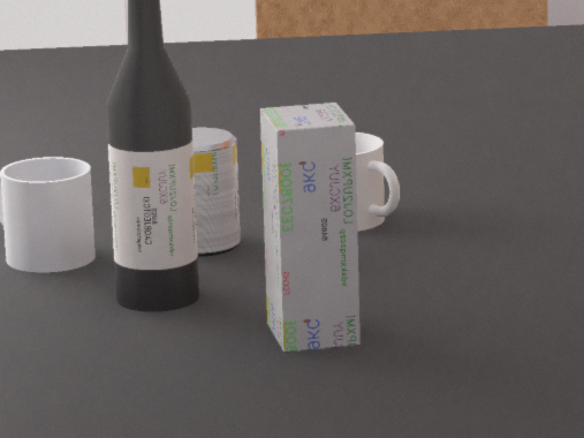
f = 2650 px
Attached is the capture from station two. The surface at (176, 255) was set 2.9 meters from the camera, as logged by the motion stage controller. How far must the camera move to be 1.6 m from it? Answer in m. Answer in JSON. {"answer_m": 1.3}
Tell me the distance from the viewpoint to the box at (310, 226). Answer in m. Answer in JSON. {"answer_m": 2.74}
